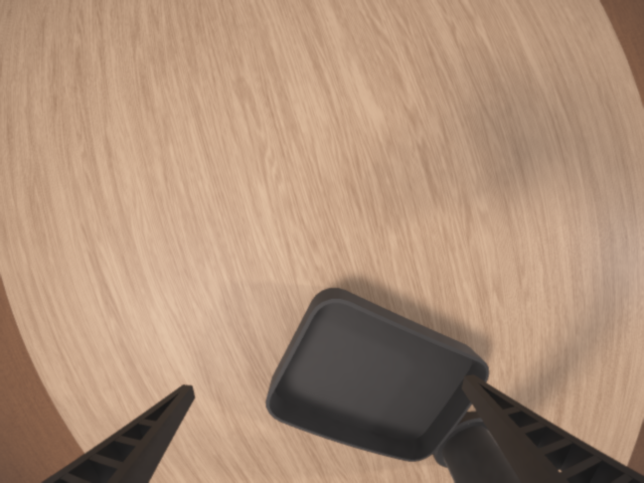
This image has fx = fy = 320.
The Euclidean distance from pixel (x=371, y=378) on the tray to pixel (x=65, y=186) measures 43cm.
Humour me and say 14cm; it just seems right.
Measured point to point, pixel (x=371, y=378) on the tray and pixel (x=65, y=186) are 43cm apart.
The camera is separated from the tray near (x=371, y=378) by 32cm.
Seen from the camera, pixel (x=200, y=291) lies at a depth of 31cm.
